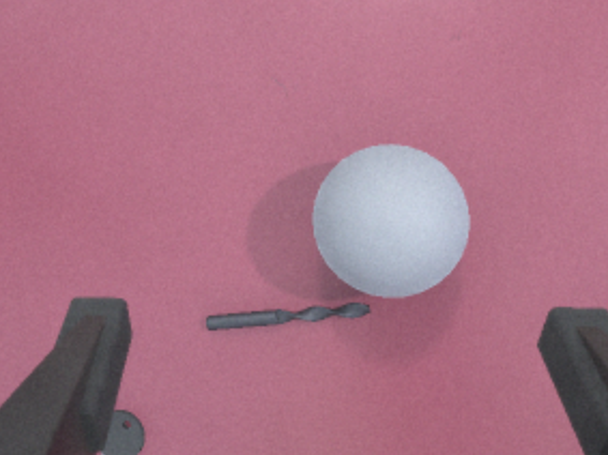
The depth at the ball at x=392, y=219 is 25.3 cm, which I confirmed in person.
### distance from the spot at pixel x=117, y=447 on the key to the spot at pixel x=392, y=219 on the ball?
19.9 cm

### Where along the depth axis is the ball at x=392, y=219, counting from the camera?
25.3 cm

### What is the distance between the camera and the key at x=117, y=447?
34 cm

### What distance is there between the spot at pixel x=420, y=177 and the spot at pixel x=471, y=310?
8.9 cm

